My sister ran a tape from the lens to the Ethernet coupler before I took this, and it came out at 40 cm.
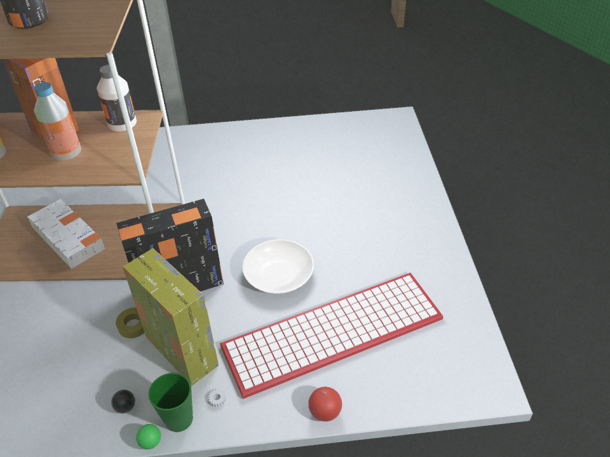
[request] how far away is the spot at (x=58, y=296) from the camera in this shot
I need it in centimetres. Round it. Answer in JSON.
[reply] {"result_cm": 139}
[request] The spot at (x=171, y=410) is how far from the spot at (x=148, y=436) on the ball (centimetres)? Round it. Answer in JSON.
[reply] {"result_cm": 7}
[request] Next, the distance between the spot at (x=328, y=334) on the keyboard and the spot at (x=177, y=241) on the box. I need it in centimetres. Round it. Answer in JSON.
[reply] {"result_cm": 35}
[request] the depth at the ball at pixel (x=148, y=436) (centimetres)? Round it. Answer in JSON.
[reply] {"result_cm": 112}
